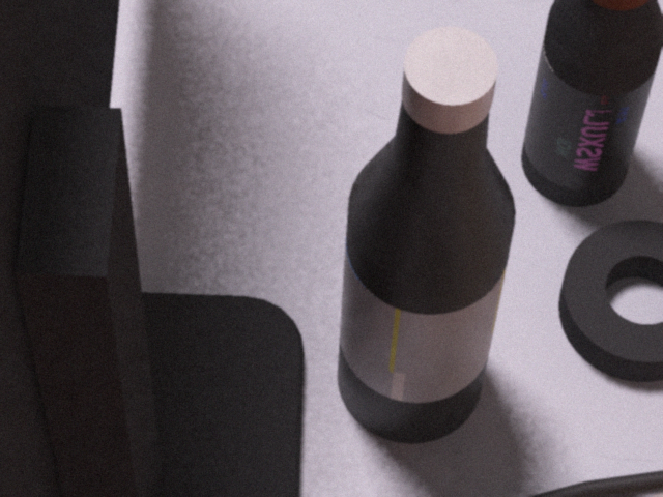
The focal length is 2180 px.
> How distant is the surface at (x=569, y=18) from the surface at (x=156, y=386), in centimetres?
22.1
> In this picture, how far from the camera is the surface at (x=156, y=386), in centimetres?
88.1
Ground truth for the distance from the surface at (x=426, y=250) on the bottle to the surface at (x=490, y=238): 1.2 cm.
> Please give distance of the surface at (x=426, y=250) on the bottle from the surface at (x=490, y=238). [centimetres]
1.2
